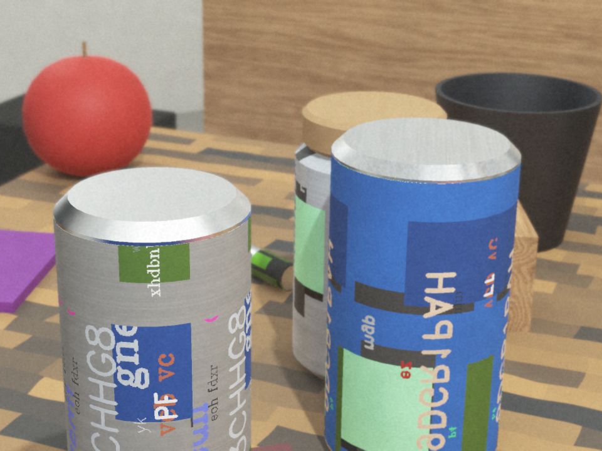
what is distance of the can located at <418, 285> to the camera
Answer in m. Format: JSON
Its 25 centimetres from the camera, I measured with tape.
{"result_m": 0.25}
